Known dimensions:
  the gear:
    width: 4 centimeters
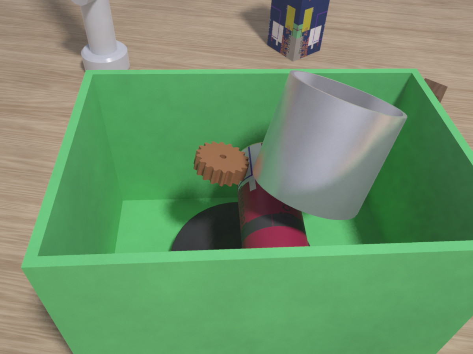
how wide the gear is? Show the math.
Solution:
Physical size = 4.0 cm (from the question)
There's nothing to calculate: the width is 4.0 cm.
